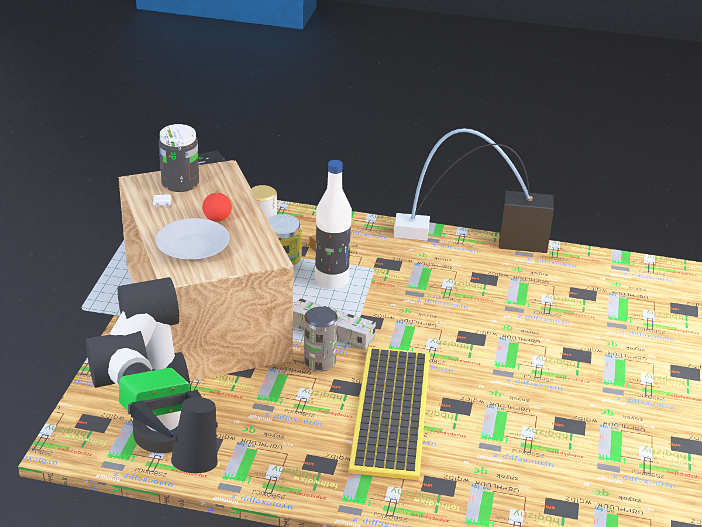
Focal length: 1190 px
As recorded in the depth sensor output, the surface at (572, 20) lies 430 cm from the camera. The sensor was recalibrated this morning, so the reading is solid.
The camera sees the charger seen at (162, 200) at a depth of 191 cm.
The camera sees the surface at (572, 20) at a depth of 430 cm.
